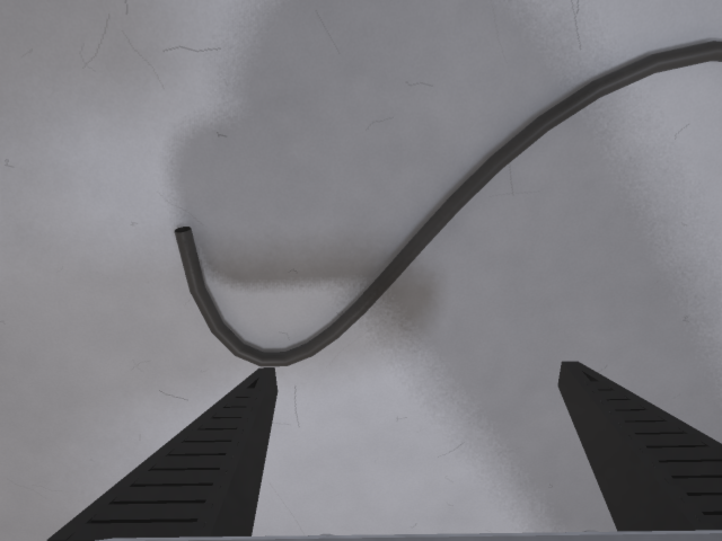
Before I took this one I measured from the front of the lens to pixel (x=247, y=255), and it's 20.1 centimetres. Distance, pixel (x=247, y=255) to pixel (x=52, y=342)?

9.4 centimetres

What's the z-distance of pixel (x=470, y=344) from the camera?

22.3 centimetres

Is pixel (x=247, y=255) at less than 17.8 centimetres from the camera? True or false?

false

